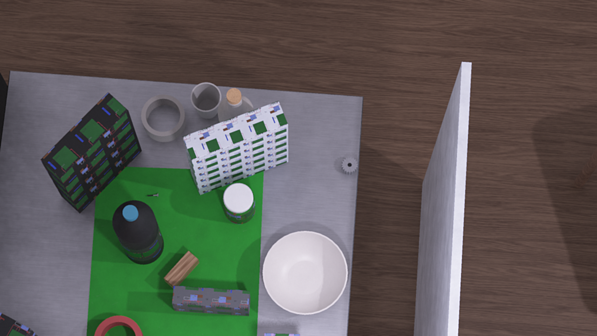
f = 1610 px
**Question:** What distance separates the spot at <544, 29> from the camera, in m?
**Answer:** 4.46

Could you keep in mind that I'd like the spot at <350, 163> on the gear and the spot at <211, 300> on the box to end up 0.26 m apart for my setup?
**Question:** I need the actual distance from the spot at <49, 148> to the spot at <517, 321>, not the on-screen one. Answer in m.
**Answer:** 1.4

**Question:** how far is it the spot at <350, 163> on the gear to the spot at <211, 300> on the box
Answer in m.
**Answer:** 0.44

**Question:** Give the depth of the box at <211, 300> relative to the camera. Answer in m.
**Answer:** 3.39

